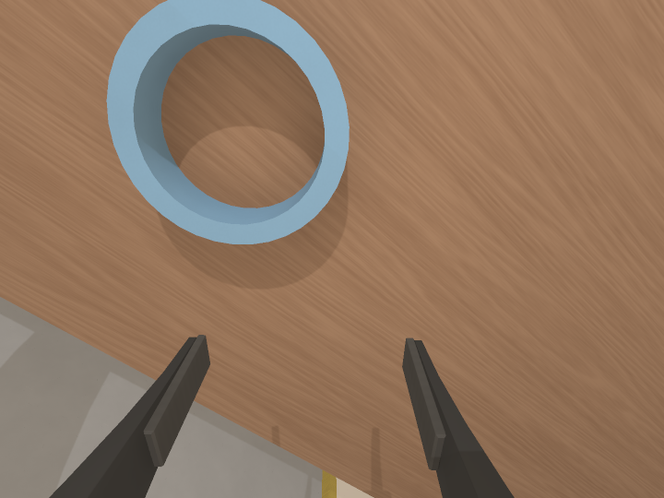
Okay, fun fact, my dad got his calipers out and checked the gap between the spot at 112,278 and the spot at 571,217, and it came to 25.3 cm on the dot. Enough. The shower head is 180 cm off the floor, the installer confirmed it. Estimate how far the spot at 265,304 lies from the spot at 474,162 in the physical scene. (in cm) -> 13.7
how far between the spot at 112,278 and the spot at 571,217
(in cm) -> 25.3
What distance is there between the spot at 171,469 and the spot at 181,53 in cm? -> 58.6
